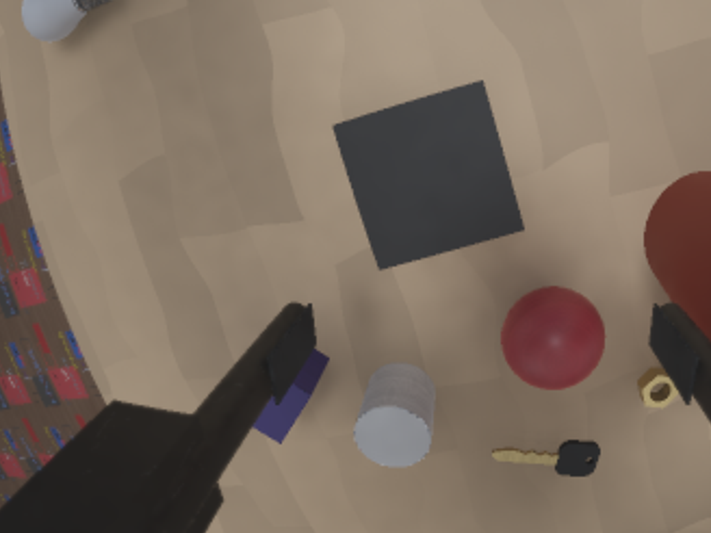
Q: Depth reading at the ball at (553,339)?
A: 0.172 m
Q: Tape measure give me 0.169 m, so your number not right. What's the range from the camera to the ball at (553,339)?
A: 0.169 m
